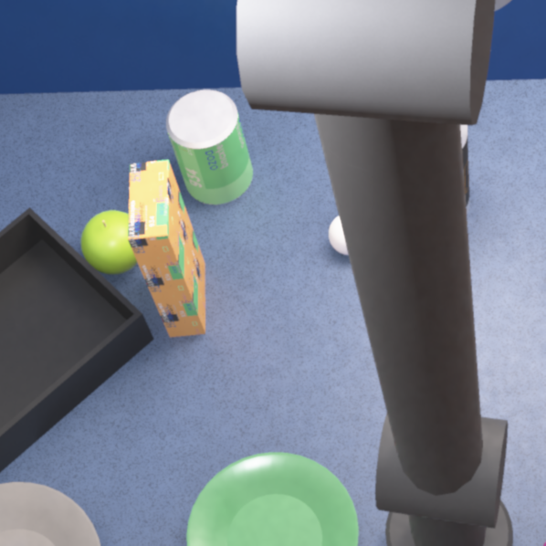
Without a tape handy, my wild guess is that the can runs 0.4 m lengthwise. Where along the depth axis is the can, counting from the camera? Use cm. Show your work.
Actual size ≈ 12.5 cm
Opposite edges: (192, 92), (229, 201)
Size in the image = √((229 - 192)² + (201 - 92)²) = 115 px
Focal length ≈ 1360 px
Depth = focal length · actual size / size in the image = 1360 · 12.5 / 115 = 147.8 cm
